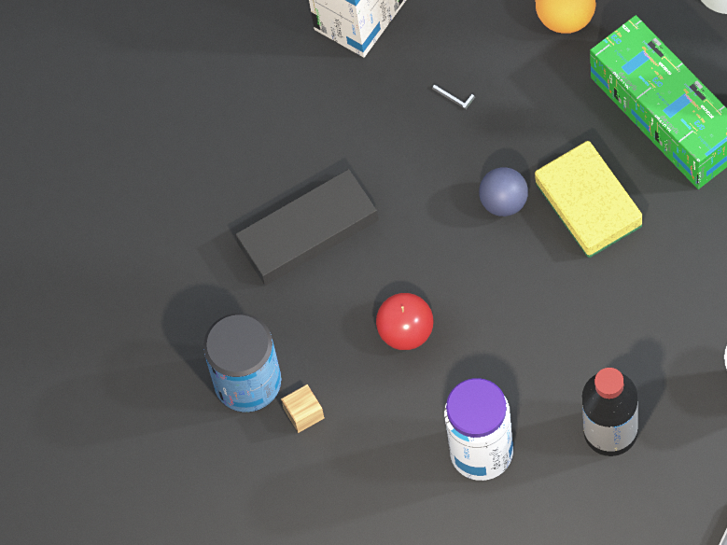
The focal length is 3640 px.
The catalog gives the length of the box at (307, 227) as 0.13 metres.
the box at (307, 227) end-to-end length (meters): 0.13
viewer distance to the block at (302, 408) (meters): 3.44
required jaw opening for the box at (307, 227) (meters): 0.06
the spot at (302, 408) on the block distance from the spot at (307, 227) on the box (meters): 0.19
